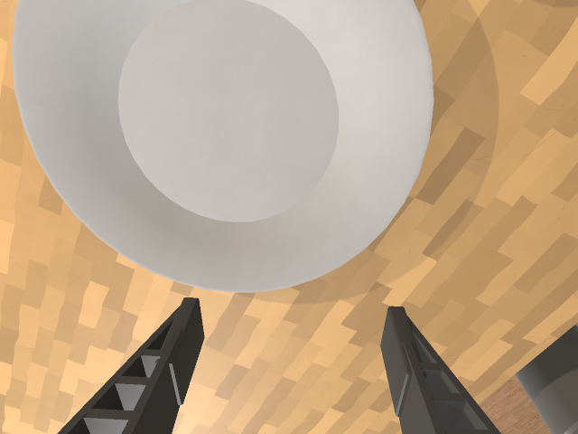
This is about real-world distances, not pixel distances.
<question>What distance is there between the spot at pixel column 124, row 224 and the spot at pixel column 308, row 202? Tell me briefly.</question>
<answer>~13.3 centimetres</answer>
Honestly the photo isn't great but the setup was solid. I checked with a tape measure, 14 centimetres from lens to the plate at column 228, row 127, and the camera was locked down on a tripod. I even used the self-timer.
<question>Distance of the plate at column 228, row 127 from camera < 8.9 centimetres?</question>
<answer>no</answer>
